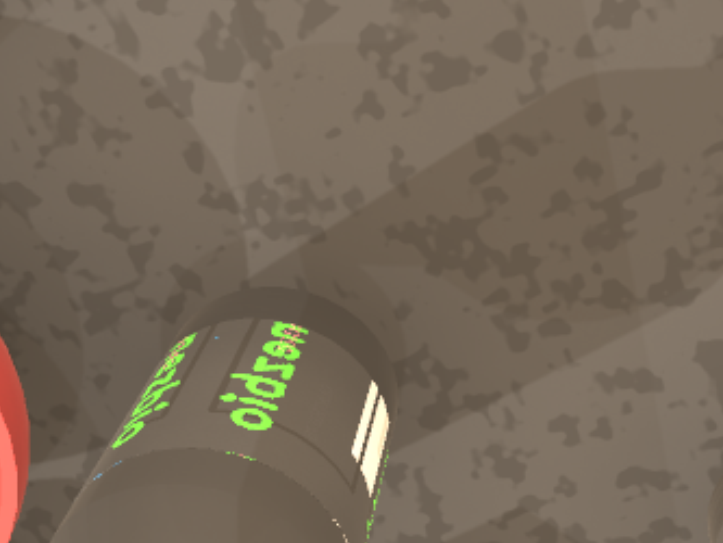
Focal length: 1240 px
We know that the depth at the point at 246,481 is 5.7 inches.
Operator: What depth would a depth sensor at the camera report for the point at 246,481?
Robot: 5.7 inches
